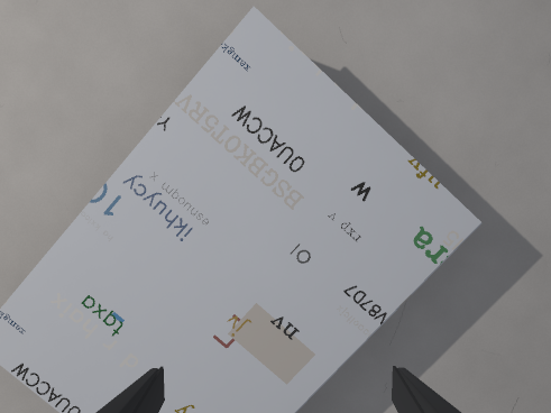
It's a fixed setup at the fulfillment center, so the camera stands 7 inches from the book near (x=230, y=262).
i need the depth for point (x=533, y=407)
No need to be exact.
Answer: 8 inches
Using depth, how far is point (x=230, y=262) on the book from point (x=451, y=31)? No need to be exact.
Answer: 6 inches
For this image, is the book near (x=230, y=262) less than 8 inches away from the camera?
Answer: yes
